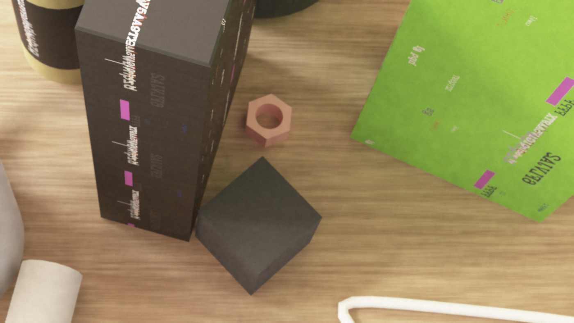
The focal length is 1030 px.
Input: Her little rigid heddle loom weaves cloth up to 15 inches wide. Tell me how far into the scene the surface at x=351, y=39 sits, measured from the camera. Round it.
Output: 19 inches.
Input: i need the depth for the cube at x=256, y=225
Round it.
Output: 16 inches.
